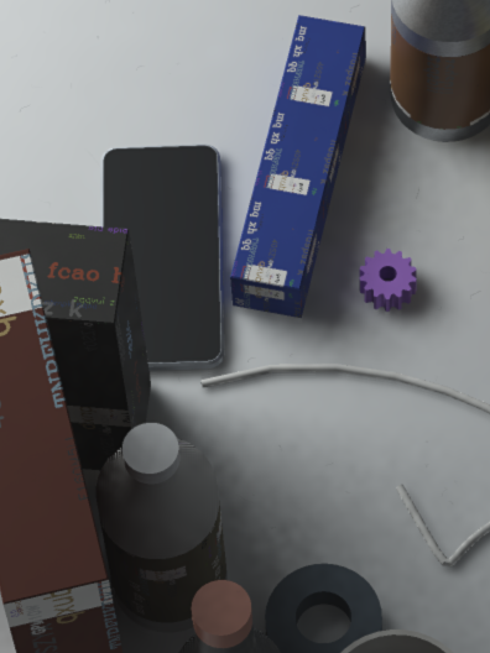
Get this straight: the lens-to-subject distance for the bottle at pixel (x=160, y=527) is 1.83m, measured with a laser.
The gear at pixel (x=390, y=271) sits 2.05m from the camera.
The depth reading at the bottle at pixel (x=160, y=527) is 1.83m.
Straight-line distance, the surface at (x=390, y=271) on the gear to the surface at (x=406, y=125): 0.11m.
